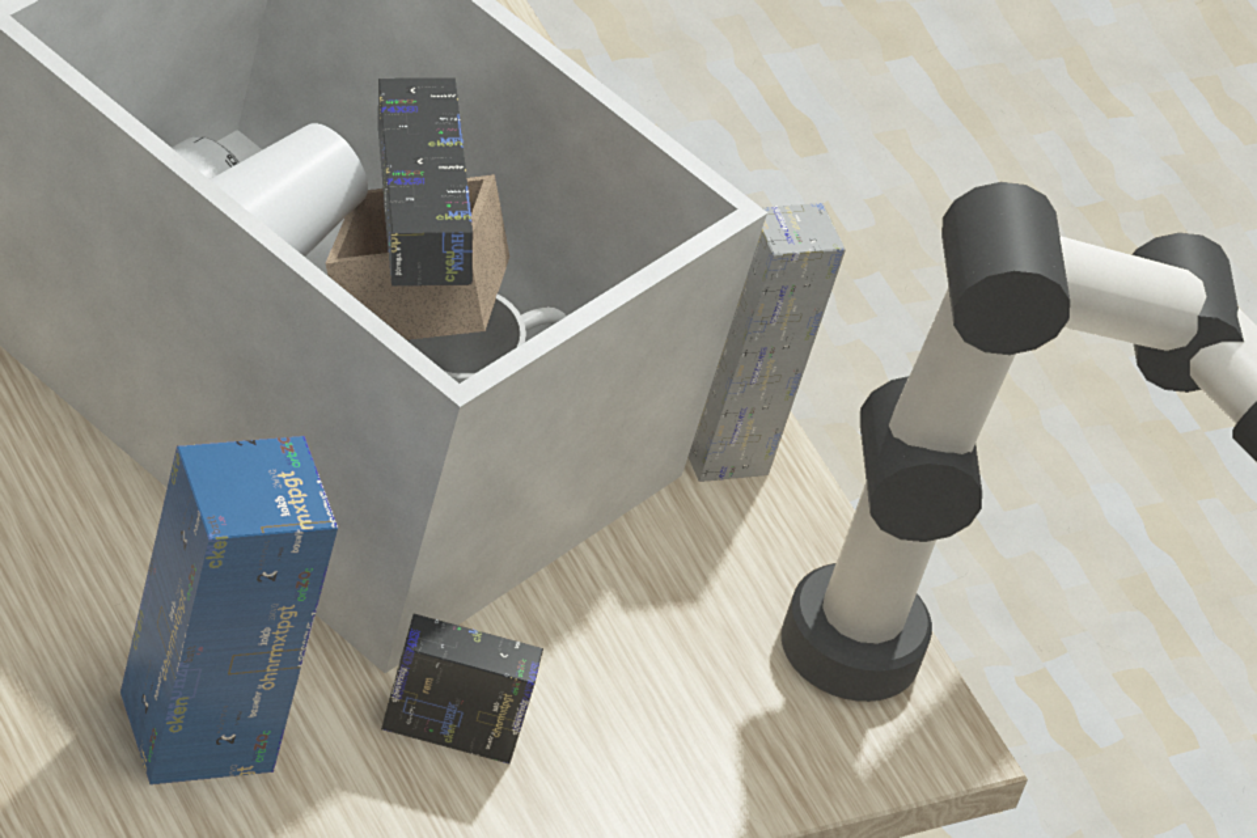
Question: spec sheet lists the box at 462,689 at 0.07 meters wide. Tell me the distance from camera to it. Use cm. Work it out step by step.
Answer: Physical size = 7.0 cm (given)
Edge pixels: (397, 671), (528, 706)
Size in the image = √((528 - 397)² + (706 - 671)²) = 136 px
Focal length ≈ 5430 px
Depth = focal length · physical size / size in the image = 5430 · 7.0 / 136 = 279.5 cm
